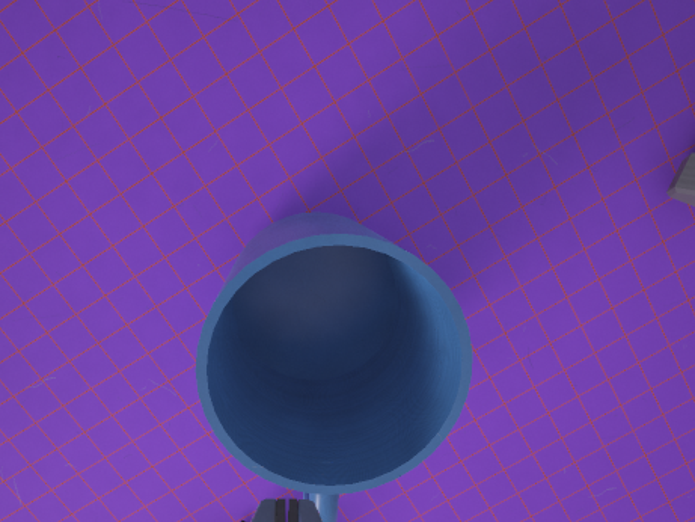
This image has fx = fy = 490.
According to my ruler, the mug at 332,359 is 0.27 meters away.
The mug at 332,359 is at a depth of 0.27 meters.
